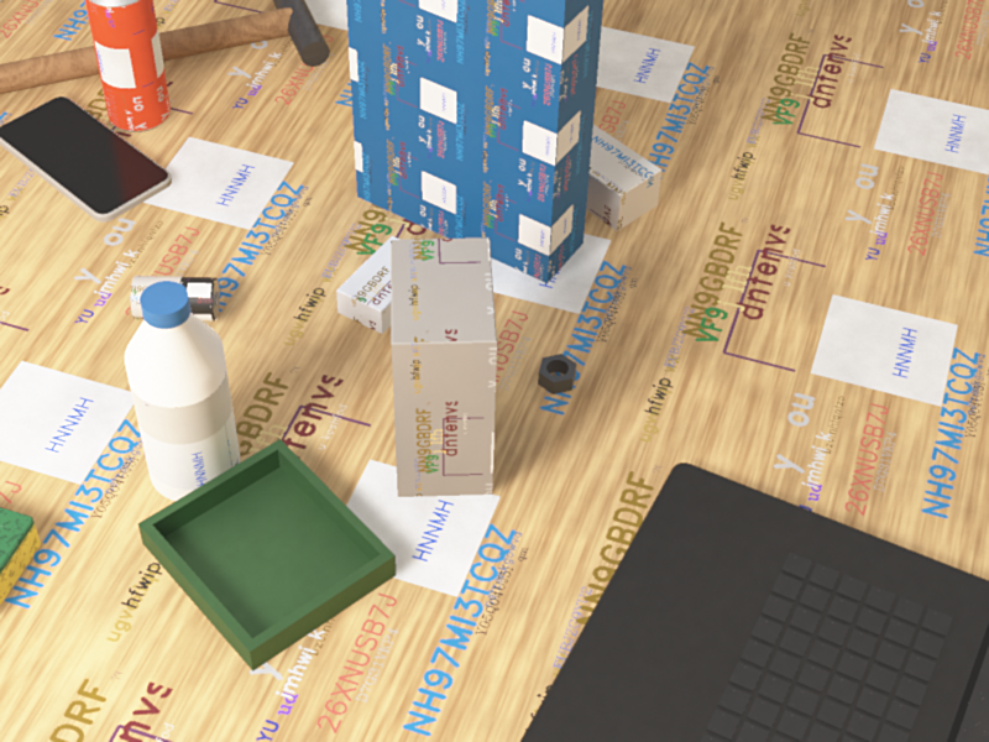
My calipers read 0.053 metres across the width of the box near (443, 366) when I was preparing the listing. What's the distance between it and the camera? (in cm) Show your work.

Actual size = 5.3 cm (your figure)
Edges: (392, 368), (495, 366)
Size in the image = √((495 - 392)² + (368 - 366)²) = 103 px
Focal length ≈ 1600 px
Depth = focal length · actual size / size in the image = 1600 · 5.3 / 103 = 82.3 cm
